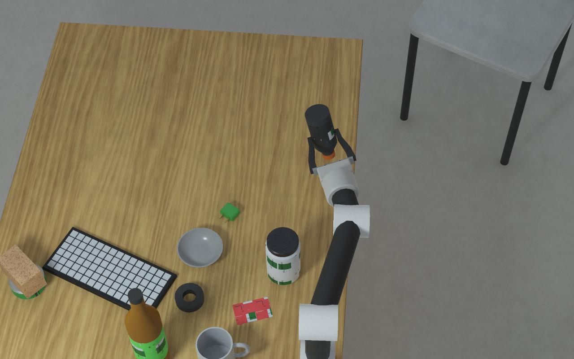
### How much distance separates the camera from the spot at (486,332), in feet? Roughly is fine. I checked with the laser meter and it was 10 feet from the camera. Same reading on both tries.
10 feet.

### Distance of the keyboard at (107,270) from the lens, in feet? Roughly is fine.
About 8 feet.

